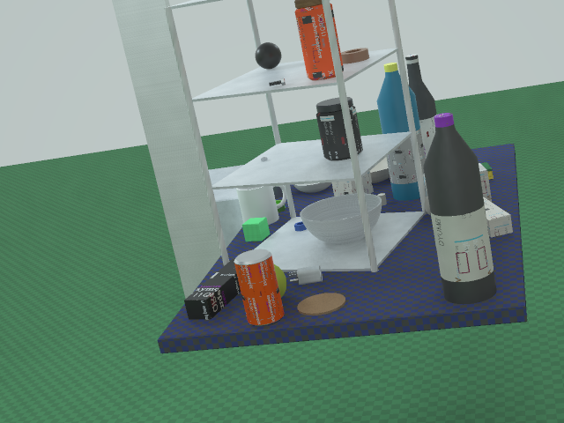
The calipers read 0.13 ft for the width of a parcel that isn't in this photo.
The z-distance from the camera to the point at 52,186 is 20 ft.
